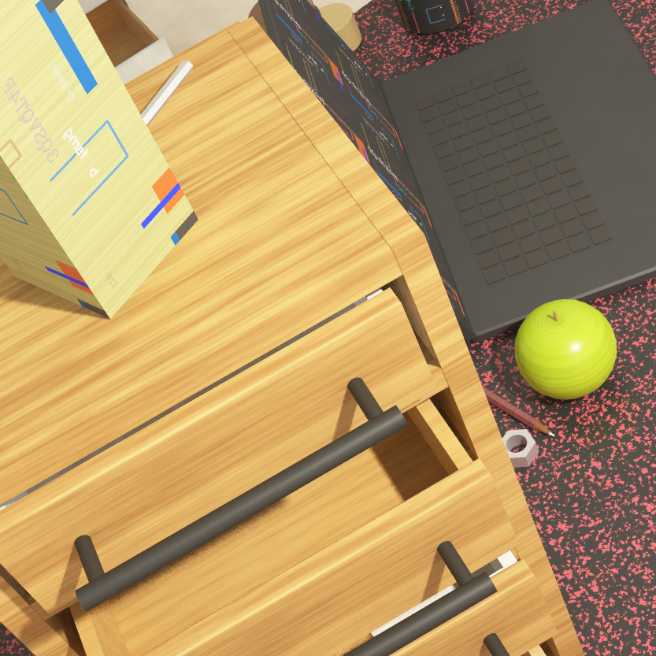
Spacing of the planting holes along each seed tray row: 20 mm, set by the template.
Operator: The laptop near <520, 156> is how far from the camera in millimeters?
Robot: 1253 mm.
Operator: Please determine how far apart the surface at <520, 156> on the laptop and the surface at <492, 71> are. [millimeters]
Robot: 128 mm.
